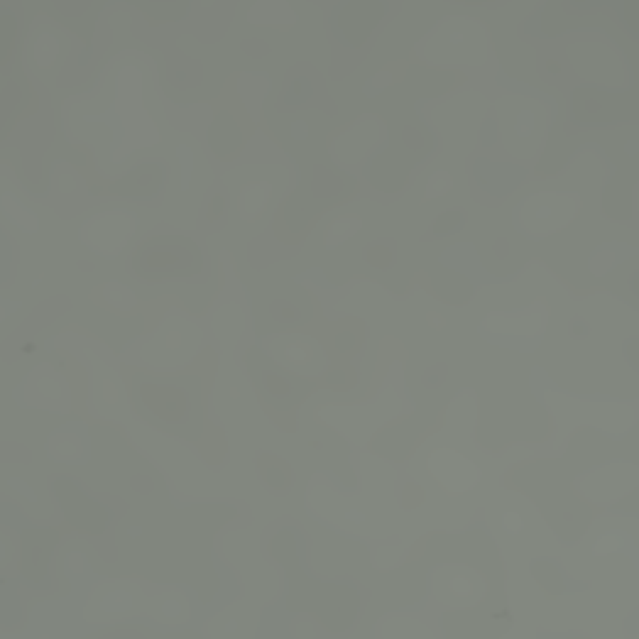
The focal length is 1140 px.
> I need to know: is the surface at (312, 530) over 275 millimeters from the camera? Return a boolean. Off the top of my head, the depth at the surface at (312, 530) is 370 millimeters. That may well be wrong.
false
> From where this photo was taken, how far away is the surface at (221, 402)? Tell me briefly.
About 220 millimeters.
